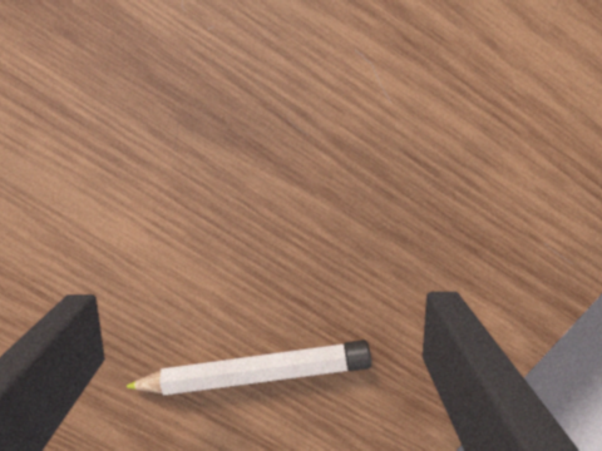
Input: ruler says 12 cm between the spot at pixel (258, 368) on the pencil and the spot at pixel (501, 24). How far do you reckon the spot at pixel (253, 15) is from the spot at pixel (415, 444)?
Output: 14.8 cm
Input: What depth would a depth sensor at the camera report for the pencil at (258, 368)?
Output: 15.1 cm
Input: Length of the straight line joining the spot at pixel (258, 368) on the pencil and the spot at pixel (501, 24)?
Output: 12 cm
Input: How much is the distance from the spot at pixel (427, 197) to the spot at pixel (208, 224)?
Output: 6.5 cm
